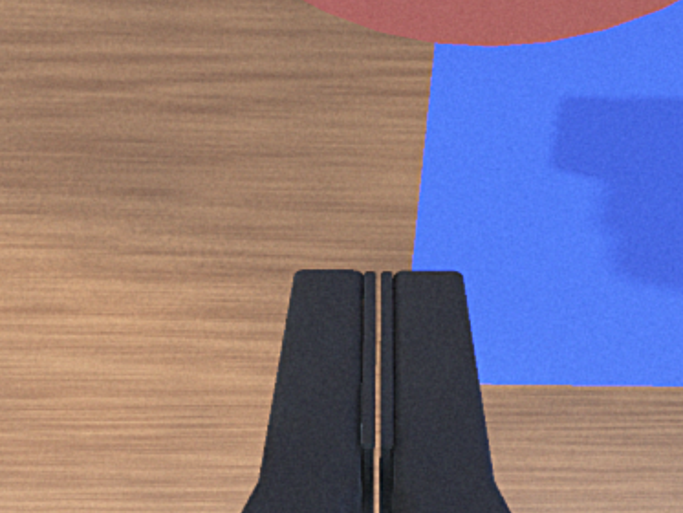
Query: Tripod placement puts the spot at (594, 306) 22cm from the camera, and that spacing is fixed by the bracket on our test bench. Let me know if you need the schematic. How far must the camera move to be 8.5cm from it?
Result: 13.5cm
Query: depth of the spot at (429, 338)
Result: ~12.6cm
